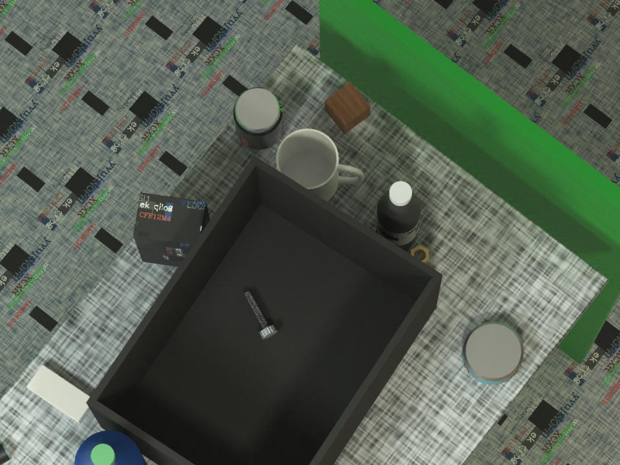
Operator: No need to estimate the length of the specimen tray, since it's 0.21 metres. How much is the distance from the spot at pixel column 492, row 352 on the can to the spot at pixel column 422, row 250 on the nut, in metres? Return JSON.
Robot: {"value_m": 0.18}
